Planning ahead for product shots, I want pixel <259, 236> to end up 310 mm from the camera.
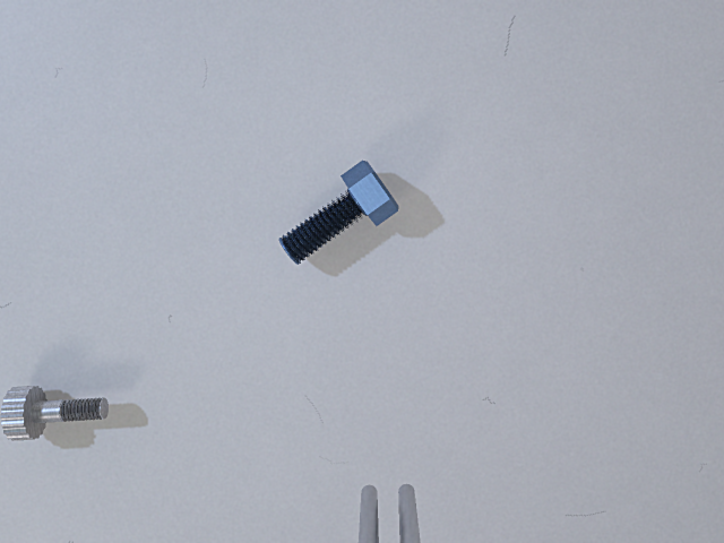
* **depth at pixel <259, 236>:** 263 mm
